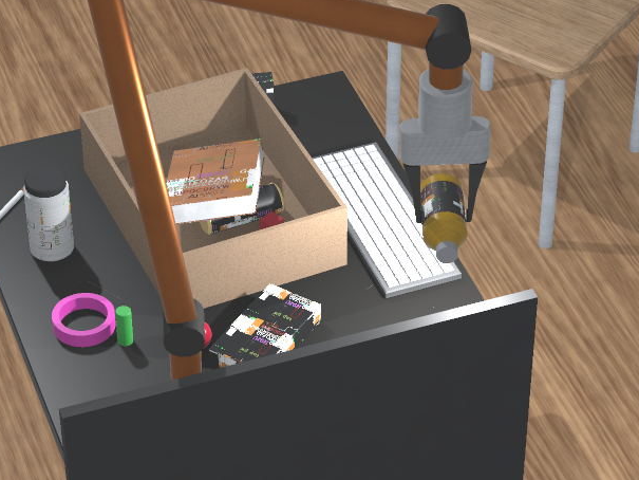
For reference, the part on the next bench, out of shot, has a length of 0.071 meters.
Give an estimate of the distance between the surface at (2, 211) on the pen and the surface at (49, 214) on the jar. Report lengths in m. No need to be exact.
Going straight from the surface at (2, 211) on the pen to the surface at (49, 214) on the jar covers 0.2 meters.
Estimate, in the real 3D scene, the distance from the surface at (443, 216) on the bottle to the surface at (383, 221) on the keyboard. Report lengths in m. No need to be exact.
The segment joining the surface at (443, 216) on the bottle and the surface at (383, 221) on the keyboard has a length of 0.6 meters.
